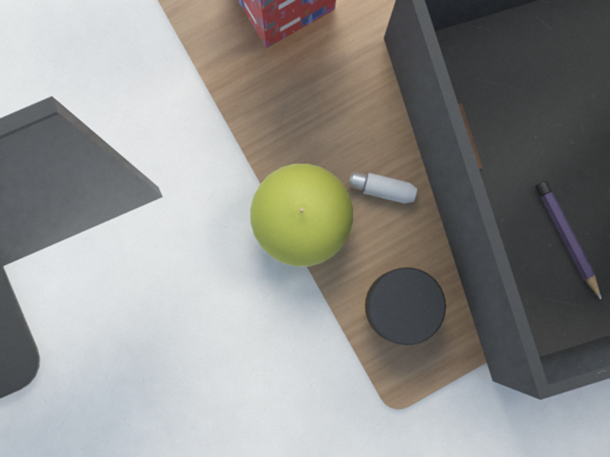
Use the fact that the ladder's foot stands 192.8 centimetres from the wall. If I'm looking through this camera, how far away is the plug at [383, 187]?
85 centimetres
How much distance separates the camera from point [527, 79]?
87.2 centimetres
